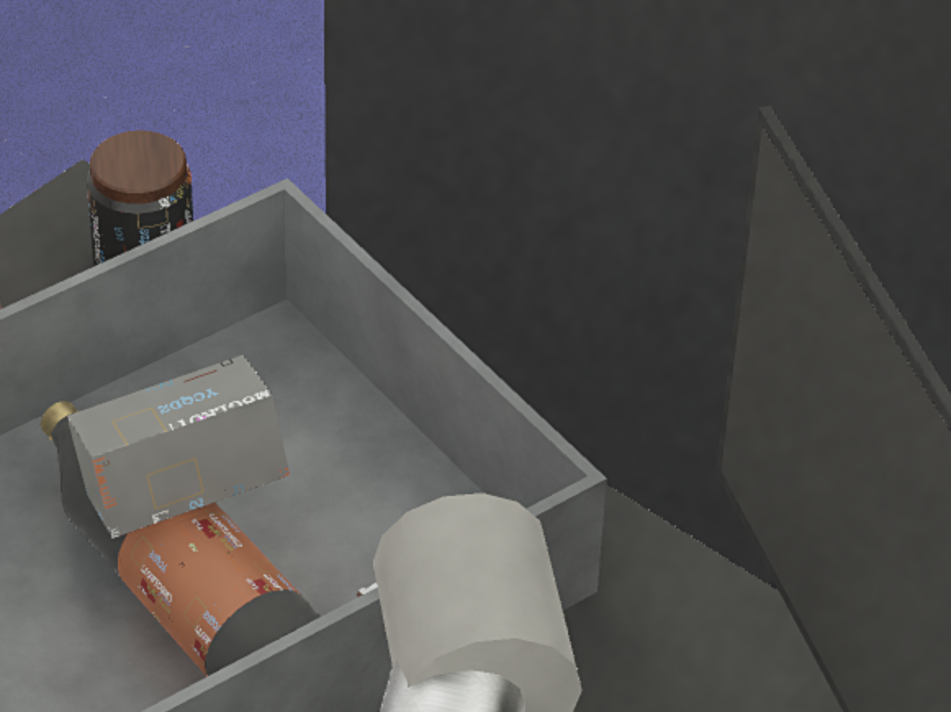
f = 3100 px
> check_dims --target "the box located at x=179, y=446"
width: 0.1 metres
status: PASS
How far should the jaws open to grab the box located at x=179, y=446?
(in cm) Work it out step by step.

True span = 10.0 cm (from the question)
Answer: 10.0 cm
